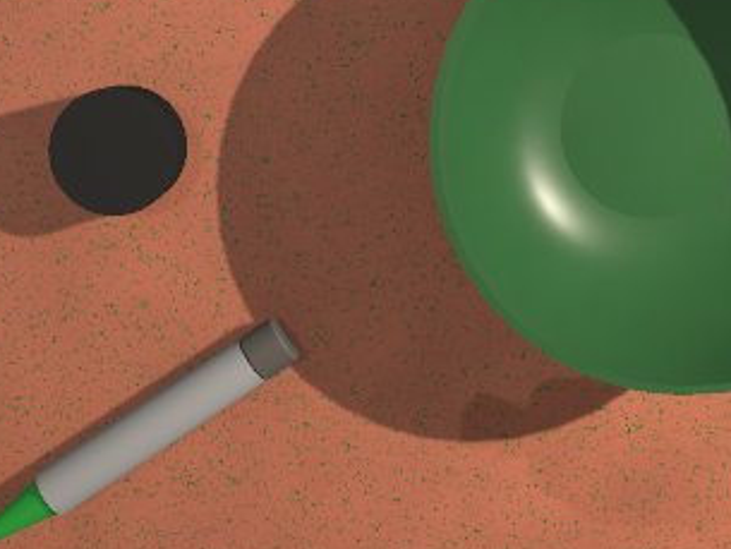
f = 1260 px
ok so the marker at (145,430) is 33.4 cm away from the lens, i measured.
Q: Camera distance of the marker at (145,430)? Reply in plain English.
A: The camera is 33.4 cm from the marker at (145,430).
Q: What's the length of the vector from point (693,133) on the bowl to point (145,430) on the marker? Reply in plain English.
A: 16.3 cm
